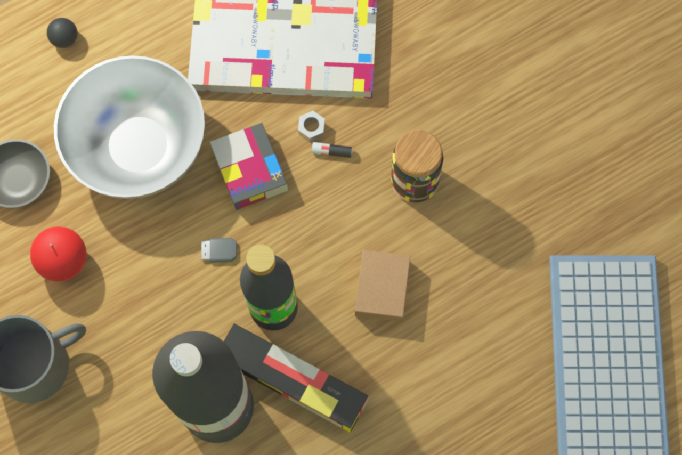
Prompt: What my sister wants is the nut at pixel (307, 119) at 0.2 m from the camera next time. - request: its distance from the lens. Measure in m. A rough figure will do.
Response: 1.7 m.

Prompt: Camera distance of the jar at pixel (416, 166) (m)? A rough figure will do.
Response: 1.5 m.

